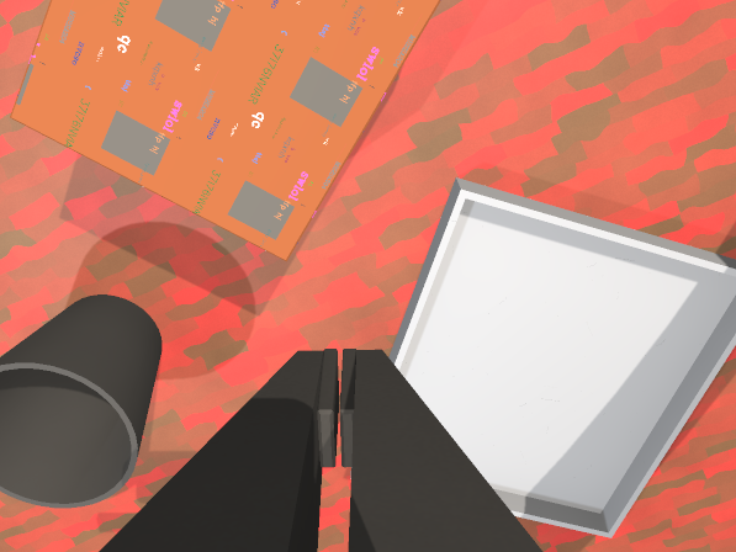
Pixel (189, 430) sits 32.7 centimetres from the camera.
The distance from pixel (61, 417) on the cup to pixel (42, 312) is 4.9 centimetres.
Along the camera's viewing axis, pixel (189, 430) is 32.7 centimetres out.
